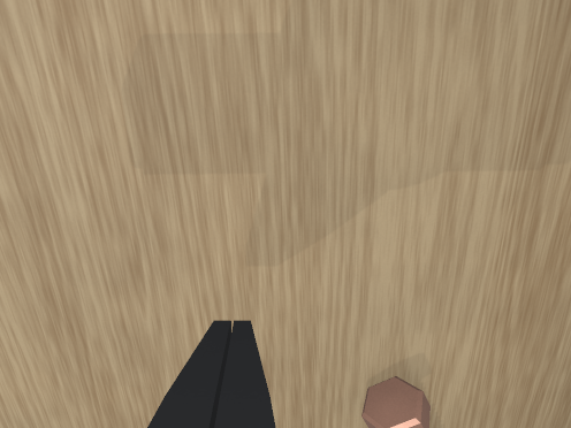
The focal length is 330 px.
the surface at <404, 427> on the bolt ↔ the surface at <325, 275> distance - 6.8 centimeters.
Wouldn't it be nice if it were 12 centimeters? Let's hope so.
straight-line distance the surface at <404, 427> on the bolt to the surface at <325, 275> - 6.8 centimeters.
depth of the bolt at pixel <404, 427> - 13.4 centimeters.
